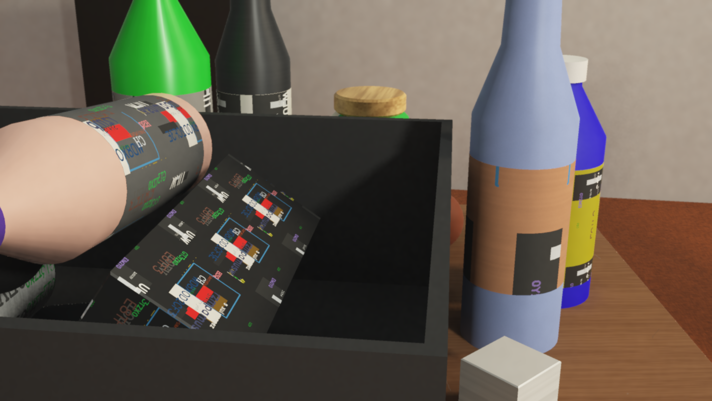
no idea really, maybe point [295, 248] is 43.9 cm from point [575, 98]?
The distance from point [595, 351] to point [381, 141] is 18.6 cm.
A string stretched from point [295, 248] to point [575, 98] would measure 20.5 cm.
